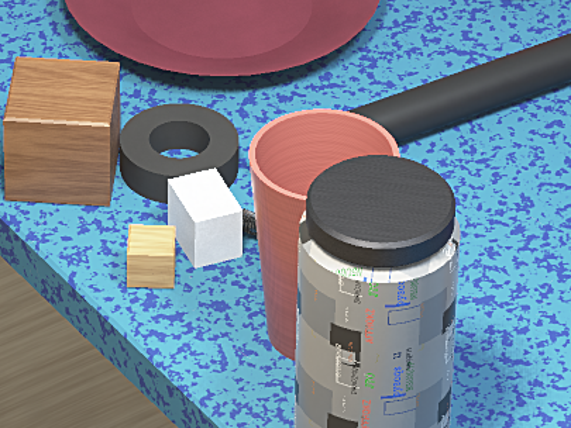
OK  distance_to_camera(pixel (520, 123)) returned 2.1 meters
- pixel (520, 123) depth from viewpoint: 2.1 meters
